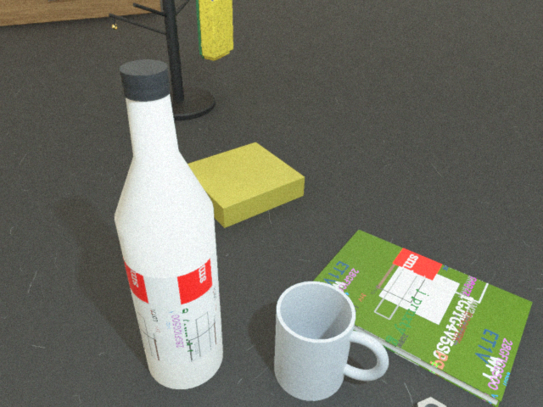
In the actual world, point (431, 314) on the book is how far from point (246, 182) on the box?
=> The segment joining point (431, 314) on the book and point (246, 182) on the box has a length of 30.9 cm.
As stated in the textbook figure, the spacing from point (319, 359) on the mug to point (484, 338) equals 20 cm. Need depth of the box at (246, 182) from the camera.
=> The box at (246, 182) has a depth from the camera of 66 cm.
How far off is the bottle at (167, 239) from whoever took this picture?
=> The depth at the bottle at (167, 239) is 32.6 cm.
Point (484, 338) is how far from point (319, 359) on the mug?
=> The Euclidean distance from point (319, 359) on the mug to point (484, 338) measures 20 cm.
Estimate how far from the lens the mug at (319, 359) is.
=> Relative to the camera, the mug at (319, 359) sits at a depth of 38.8 cm.
